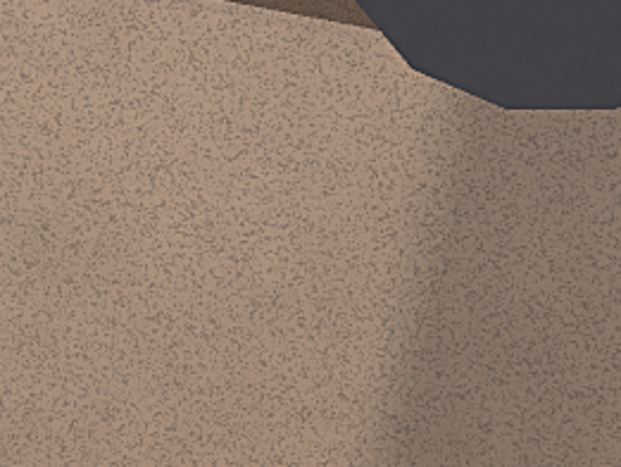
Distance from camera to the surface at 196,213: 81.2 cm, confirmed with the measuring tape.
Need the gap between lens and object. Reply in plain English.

The depth is 81.2 cm.

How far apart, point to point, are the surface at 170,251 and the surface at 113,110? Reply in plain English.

4.2 cm

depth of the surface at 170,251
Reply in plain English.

82 cm.

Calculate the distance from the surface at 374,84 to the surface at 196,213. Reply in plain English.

6.3 cm

